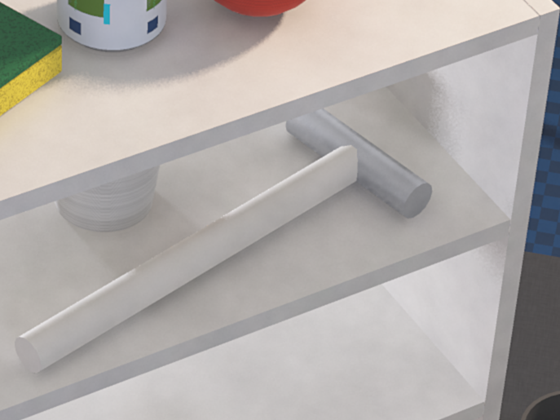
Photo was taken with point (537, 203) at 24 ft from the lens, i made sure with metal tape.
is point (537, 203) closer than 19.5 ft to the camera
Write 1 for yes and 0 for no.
0
